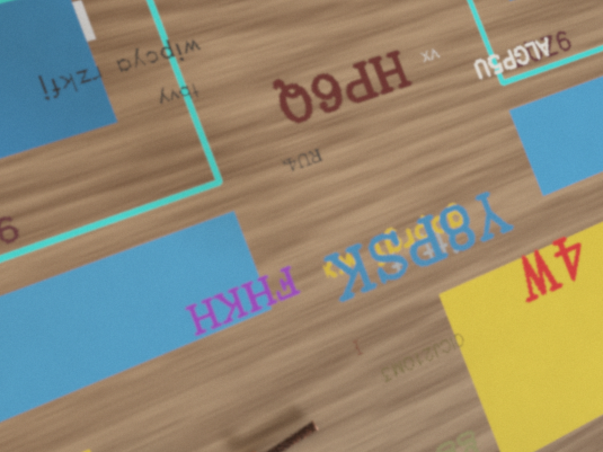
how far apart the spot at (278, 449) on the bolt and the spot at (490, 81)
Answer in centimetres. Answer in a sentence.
The distance is about 11.8cm.

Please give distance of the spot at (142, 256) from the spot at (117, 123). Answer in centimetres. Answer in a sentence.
It comes to 3.4cm.

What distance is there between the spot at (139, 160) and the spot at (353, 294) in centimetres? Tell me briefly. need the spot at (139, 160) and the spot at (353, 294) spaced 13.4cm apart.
~6.5cm

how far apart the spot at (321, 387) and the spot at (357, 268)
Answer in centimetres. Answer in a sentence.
It's about 3.2cm.

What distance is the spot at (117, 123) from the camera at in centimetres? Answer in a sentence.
The spot at (117, 123) sits about 14.2cm away.

